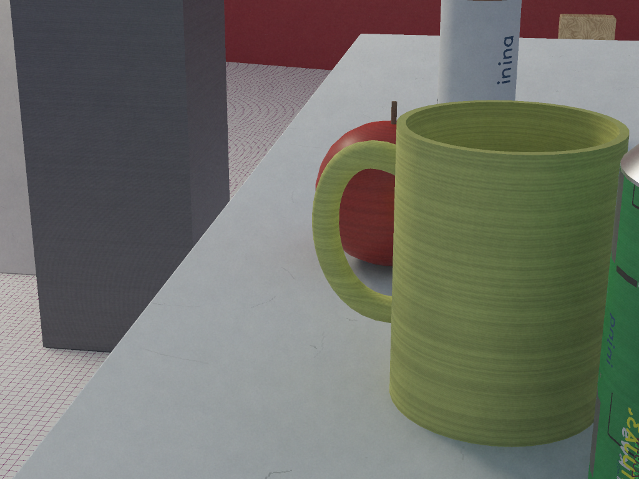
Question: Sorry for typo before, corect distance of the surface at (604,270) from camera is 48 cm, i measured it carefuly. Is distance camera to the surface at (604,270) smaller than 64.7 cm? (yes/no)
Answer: Yes.

